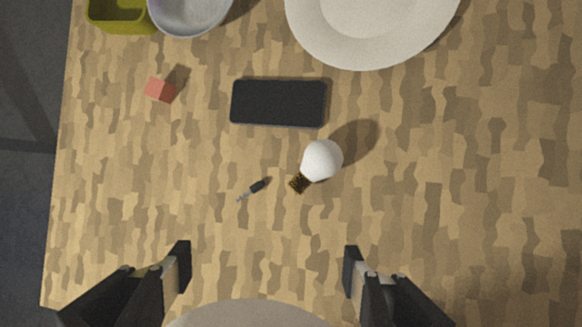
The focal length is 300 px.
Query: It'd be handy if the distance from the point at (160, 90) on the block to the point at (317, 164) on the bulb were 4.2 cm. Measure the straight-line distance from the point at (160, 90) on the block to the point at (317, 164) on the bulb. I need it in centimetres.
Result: Measured in 3D, the distance from the point at (160, 90) on the block to the point at (317, 164) on the bulb is 27.8 cm.
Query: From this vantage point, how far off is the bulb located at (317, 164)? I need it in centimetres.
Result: The scene depth at the bulb located at (317, 164) is 37.2 cm.
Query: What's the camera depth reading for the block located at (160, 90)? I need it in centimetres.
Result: In camera coordinates, the block located at (160, 90) has a depth of 46.1 cm.
